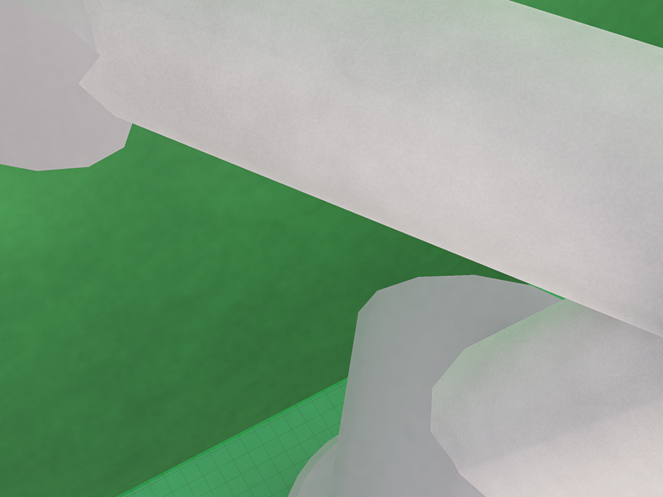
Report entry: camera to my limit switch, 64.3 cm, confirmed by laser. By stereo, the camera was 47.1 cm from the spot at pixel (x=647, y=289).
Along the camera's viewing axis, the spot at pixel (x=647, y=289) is 47.1 cm out.
